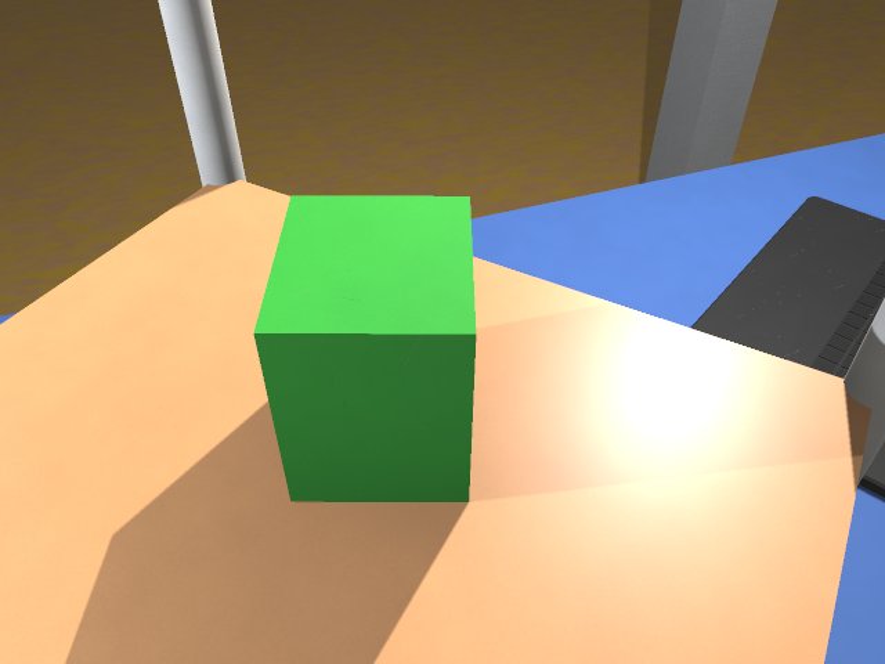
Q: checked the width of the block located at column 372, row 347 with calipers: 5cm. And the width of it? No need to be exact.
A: 5cm
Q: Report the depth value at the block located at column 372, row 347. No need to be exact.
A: 18cm
